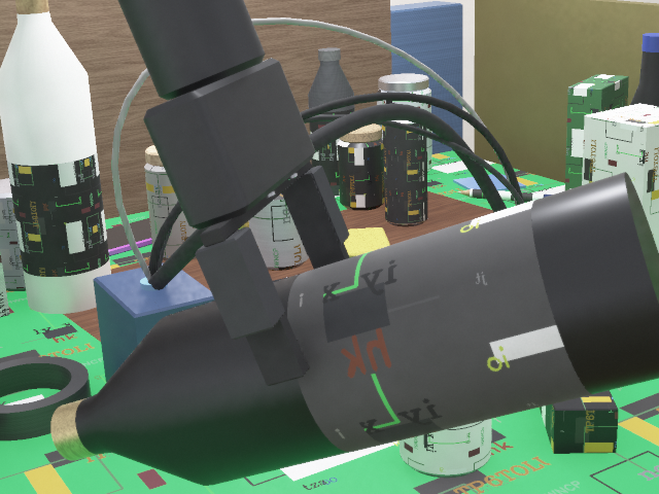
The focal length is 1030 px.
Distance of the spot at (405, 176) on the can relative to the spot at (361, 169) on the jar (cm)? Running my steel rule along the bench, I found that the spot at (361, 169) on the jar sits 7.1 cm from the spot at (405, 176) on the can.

7.1 cm

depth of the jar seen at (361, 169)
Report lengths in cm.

104 cm

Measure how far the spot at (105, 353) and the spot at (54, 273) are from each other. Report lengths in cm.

15.4 cm

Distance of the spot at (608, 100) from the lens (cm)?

92.9 cm

